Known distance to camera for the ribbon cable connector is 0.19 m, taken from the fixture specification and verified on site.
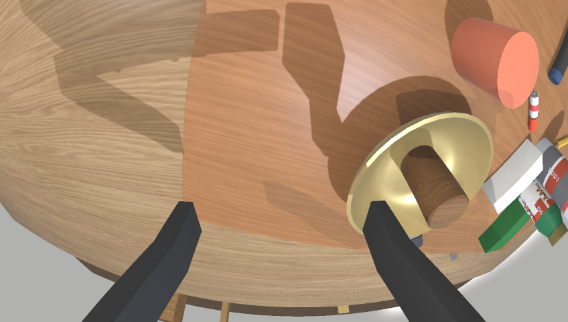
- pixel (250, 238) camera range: 0.22 m
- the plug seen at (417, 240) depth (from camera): 0.22 m
